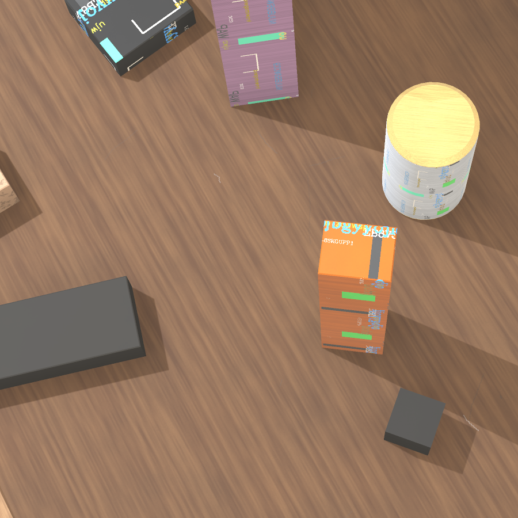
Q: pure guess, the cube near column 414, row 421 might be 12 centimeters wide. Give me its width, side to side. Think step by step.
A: Depth ≈ 99.8 cm
Opposite edges: (391, 413), (436, 429)
Apparent size = √((436 − 391)² + (429 − 413)²) = 48 px
Focal length ≈ 1370 px
Actual size = depth × apparent size / focal length = 99.8 × 48 / 1370 = 3.5 cm
